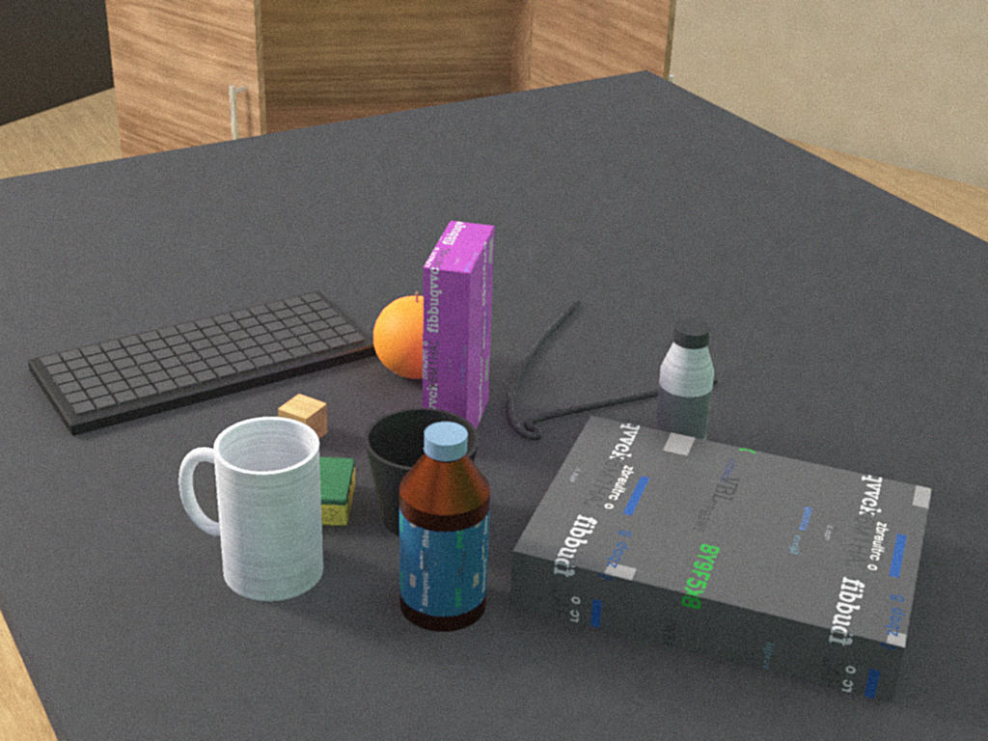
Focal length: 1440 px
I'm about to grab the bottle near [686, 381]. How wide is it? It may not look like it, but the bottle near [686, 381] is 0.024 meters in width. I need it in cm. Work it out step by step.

Real span = 2.4 cm, as given
No estimate is needed, so the answer is 2.4 cm.
